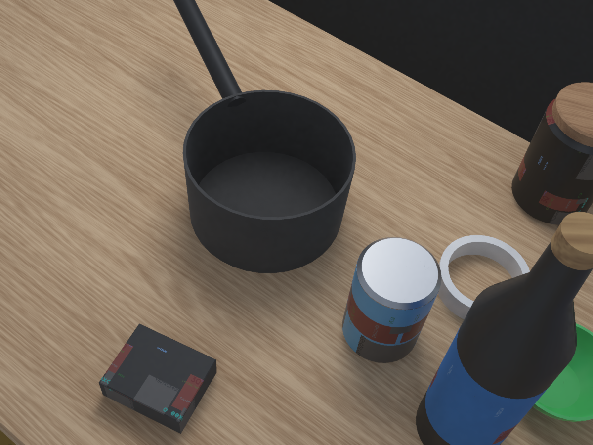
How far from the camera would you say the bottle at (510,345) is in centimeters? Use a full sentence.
The camera sees the bottle at (510,345) at a depth of 48.6 centimetres.

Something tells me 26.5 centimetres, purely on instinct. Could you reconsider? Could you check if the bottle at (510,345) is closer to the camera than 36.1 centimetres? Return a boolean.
False

